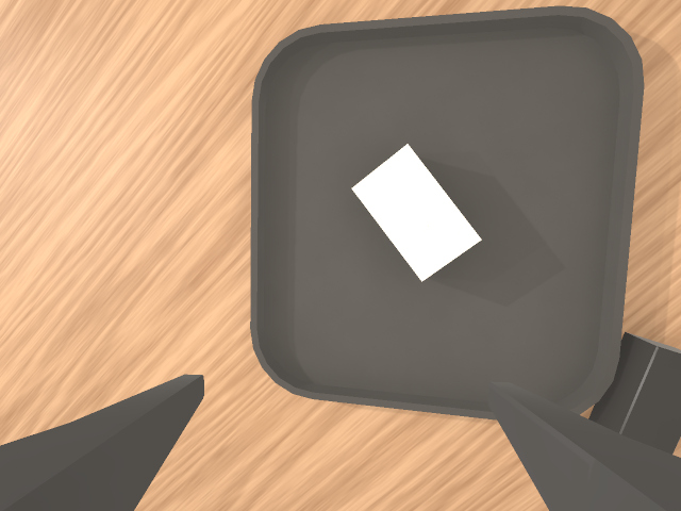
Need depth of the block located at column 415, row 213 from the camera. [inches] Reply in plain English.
Roughly 8.5 inches from the viewpoint.
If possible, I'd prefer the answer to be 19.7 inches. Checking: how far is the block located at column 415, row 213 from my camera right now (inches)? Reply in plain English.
Roughly 8.5 inches from the viewpoint.
